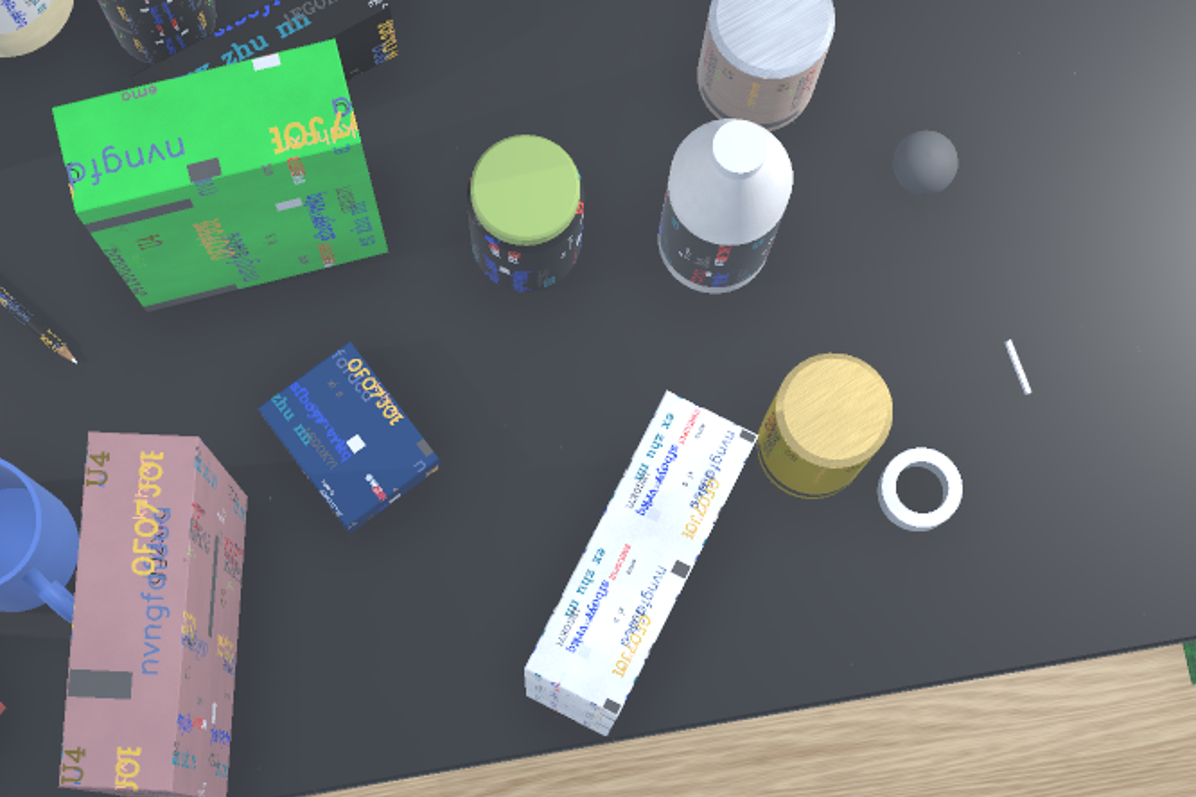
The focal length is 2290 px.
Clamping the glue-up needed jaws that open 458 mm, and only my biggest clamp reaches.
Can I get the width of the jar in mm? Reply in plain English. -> That'd be about 65 mm.
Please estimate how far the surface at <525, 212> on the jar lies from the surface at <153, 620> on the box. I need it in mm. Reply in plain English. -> I'd say 322 mm.
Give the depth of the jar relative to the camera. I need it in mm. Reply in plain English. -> Somewhere near 1314 mm.
